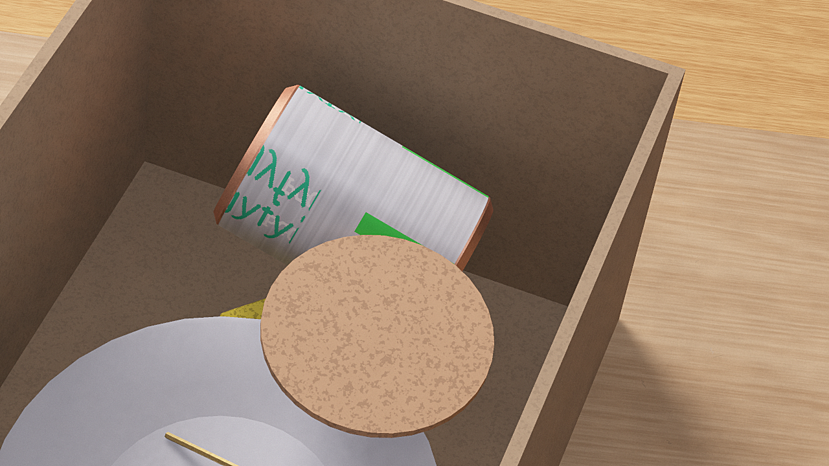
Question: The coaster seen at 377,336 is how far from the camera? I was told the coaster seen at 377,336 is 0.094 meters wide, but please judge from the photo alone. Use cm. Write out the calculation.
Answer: True span ≈ 10.1 cm
Endpoints: (261, 315), (491, 356)
Span in pixels = √((491 - 261)² + (356 - 315)²) = 234 px
Focal length ≈ 2470 px
Distance from the camera = focal length · true span / span in pixels = 2470 · 10.1 / 234 = 106.6 cm
